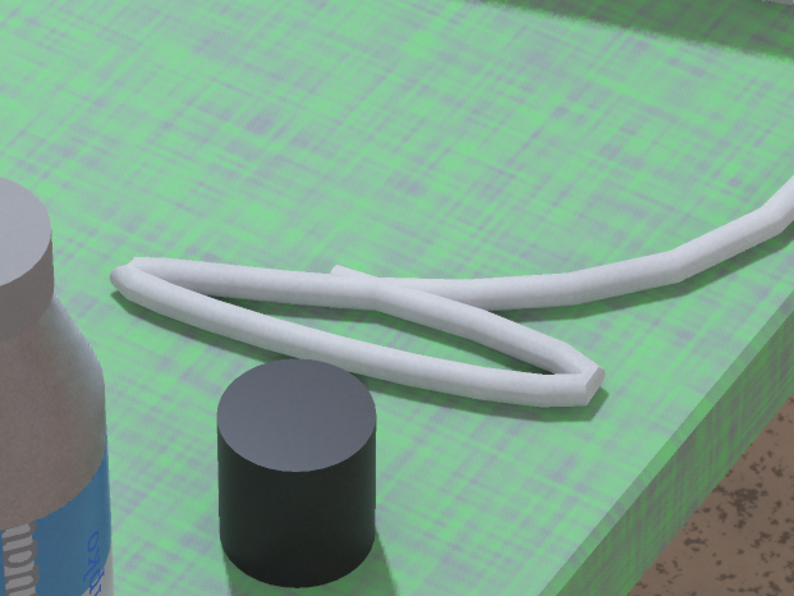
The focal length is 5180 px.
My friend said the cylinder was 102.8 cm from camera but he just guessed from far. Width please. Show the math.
Depth ≈ 97.8 cm
Edges: (217, 473), (375, 473)
Span in pixels = 375 − 217 = 158 px
Actual span = depth × span in pixels / focal length = 97.8 × 158 / 5180 = 3.0 cm
